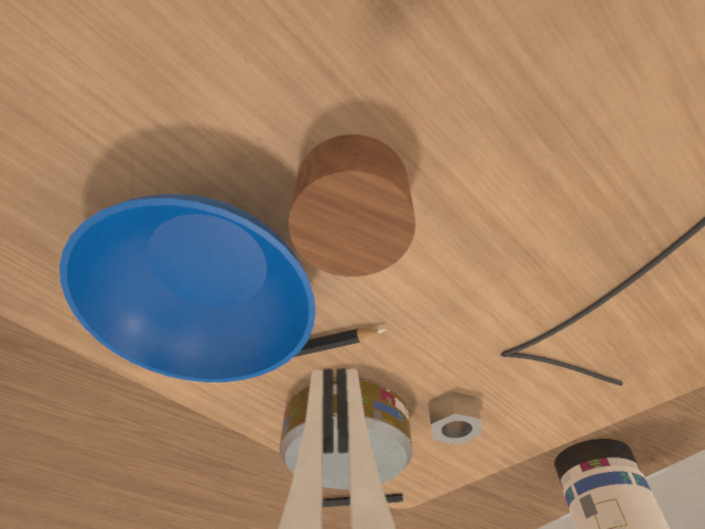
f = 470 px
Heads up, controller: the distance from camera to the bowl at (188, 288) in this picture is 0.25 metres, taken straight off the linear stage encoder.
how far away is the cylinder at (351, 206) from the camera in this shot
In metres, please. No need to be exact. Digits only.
0.18

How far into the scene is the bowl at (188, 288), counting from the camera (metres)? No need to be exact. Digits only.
0.25

